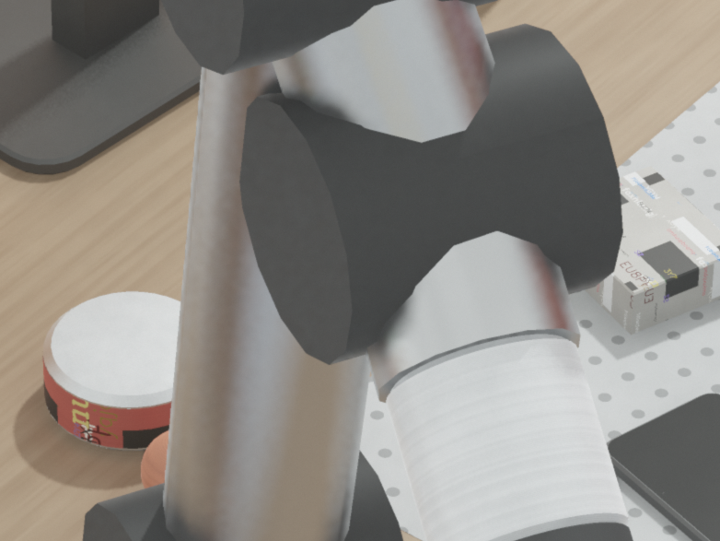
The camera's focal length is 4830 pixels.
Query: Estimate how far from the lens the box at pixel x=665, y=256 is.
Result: about 2.38m
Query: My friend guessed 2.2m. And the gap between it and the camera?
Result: about 2.38m
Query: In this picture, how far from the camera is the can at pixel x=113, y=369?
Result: about 2.3m
